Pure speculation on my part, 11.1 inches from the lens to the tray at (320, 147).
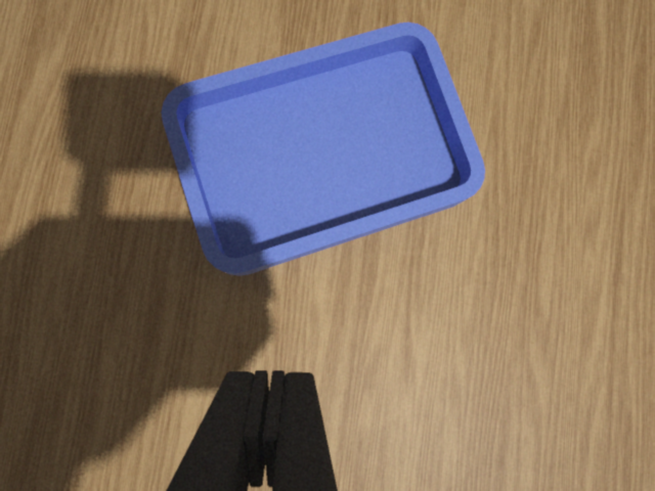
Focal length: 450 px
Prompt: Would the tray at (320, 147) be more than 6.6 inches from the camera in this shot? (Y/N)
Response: Y

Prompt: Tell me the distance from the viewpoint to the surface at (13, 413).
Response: 8.5 inches

